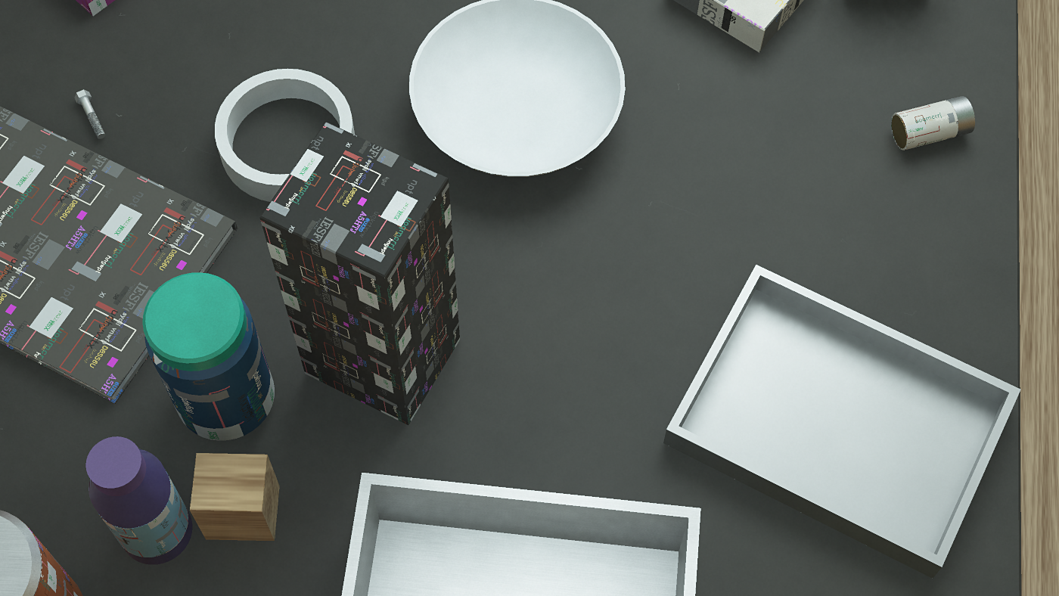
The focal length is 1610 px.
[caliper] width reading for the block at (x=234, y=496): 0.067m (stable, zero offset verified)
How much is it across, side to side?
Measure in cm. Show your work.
Actual span ≈ 6.7 cm (as stated)
There's nothing to calculate: the width is 6.7 cm.
